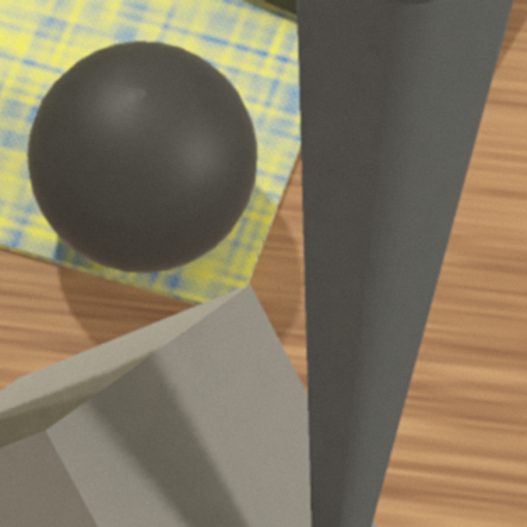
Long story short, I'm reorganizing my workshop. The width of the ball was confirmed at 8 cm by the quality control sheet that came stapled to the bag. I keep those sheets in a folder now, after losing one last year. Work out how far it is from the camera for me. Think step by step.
Physical size = 8.0 cm (given)
Edge pixels: (27, 157), (256, 157)
Size in pixels = 256 - 27 = 229 px
Focal length ~ 3130 px
Depth = focal length * physical size / size in pixels = 3130 * 8.0 / 229 = 109.3 cm
